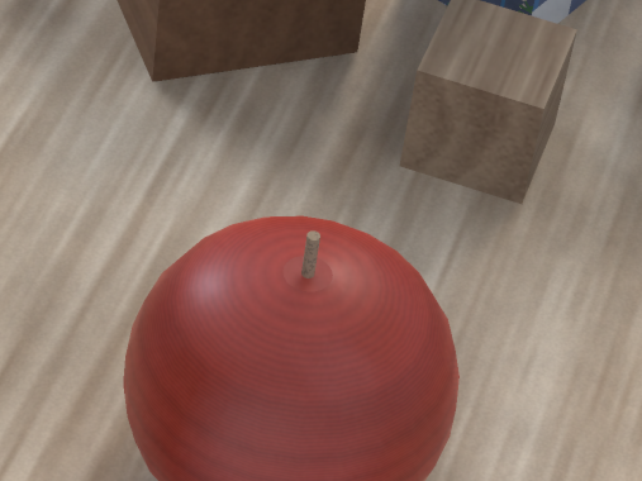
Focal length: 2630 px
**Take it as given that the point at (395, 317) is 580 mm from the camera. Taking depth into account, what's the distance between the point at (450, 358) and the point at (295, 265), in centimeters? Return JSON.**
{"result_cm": 4.3}

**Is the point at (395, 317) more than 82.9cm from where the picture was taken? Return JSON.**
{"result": false}

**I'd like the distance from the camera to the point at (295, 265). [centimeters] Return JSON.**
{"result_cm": 58.1}

